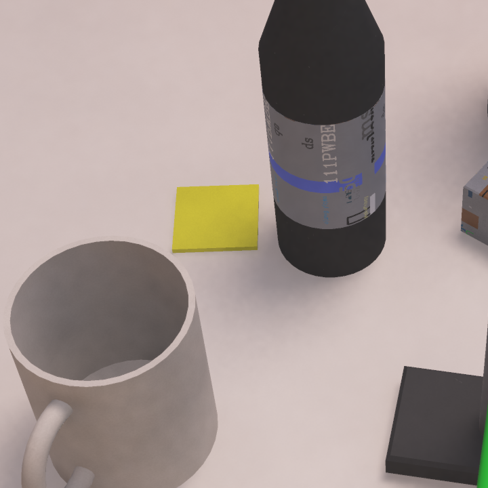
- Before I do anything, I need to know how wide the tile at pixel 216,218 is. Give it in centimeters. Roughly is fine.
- 5 centimeters
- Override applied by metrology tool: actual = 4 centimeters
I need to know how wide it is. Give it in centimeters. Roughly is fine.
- 4 centimeters
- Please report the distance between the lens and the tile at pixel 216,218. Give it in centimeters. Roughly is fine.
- 64 centimeters
